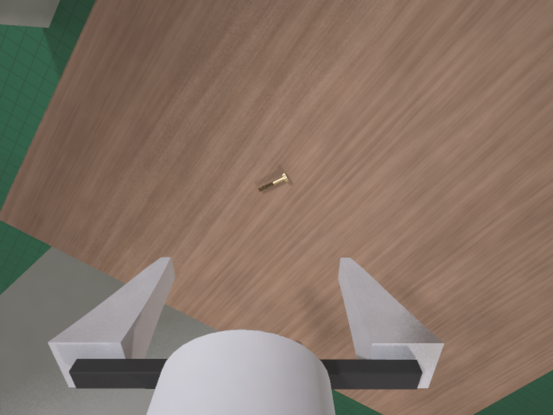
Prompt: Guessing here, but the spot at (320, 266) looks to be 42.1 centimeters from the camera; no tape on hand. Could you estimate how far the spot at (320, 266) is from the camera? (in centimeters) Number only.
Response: 35.2

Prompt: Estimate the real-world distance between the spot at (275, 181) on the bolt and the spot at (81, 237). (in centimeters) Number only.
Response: 21

